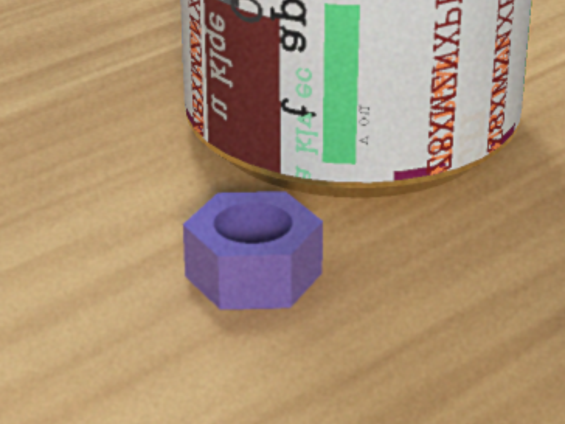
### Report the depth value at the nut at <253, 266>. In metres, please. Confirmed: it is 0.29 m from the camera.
0.29 m

